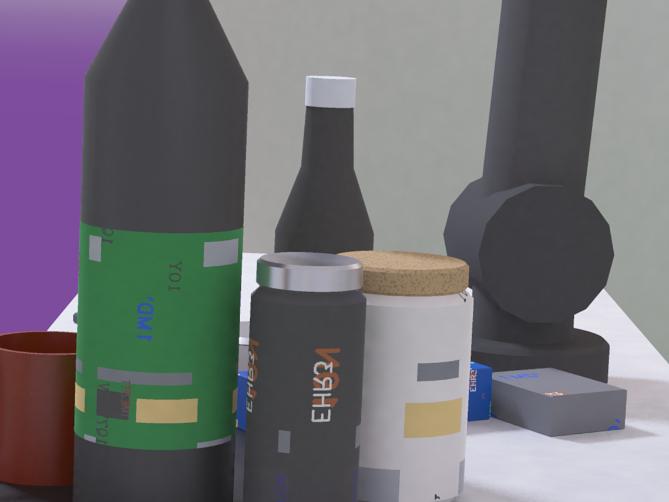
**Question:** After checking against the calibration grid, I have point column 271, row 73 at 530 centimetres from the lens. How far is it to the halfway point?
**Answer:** 265 centimetres

